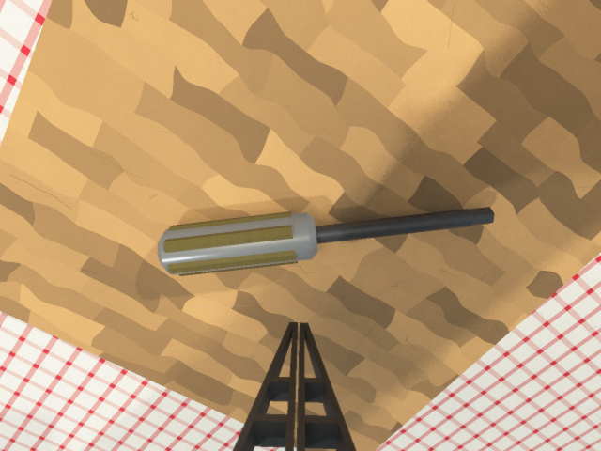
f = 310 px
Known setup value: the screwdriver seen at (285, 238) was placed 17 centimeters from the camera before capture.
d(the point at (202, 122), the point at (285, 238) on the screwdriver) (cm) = 8.2
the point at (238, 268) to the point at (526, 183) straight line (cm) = 18.6
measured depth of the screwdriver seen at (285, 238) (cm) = 17
